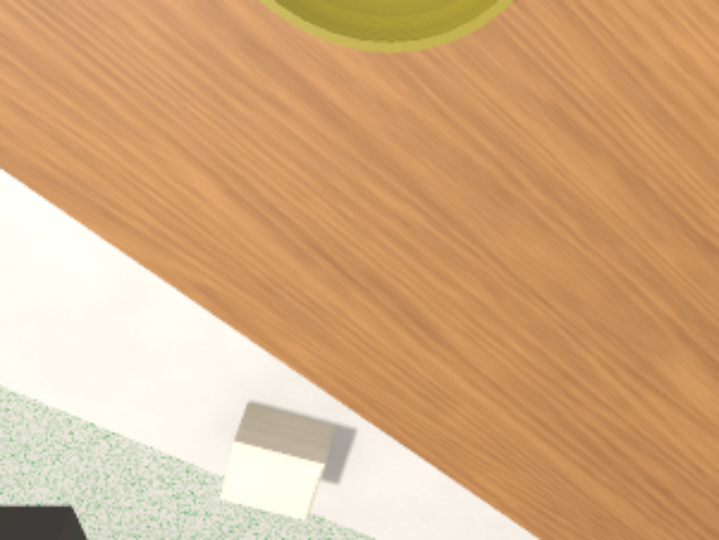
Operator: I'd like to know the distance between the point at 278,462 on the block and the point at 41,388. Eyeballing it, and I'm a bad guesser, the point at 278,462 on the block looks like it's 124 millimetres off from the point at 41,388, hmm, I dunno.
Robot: 102 millimetres
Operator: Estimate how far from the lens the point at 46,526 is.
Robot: 115 millimetres
